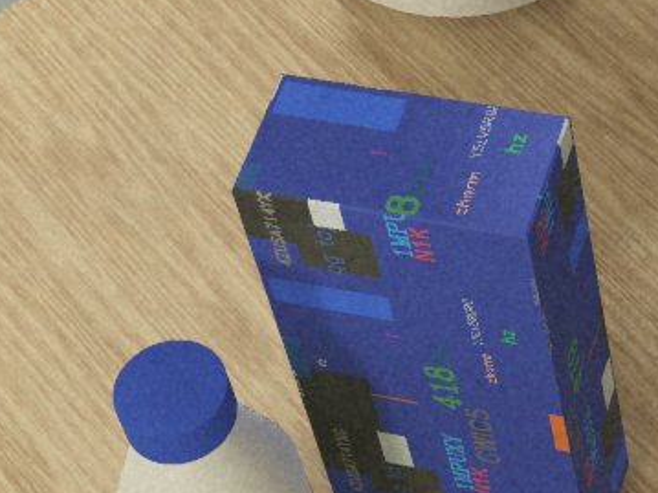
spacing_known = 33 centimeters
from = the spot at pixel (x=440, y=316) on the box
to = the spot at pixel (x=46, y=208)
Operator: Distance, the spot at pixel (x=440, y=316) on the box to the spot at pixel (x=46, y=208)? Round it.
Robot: 33 centimeters
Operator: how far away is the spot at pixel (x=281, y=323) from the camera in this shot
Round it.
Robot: 98 centimeters
